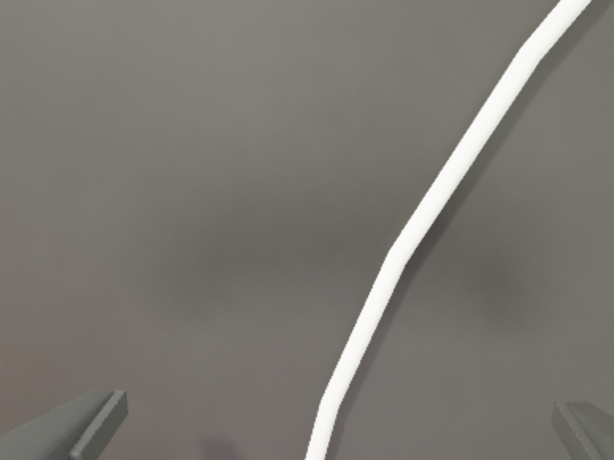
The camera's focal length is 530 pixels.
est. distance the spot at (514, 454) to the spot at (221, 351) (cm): 9.4
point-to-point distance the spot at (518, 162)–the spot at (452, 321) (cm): 4.7
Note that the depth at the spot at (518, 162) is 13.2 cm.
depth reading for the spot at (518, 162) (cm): 13.2
